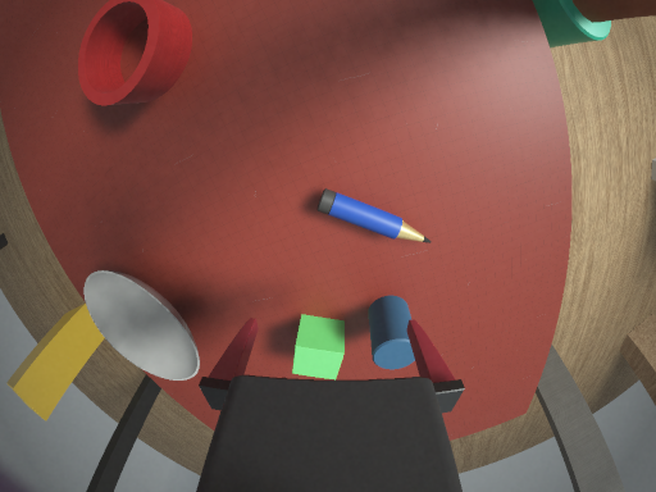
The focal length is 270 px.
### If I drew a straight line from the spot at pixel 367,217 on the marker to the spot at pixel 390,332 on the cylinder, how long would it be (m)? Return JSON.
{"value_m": 0.097}

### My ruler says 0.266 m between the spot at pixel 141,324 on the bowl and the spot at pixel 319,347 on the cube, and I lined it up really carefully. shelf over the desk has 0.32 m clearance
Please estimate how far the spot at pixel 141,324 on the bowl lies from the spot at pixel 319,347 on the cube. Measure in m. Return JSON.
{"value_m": 0.266}

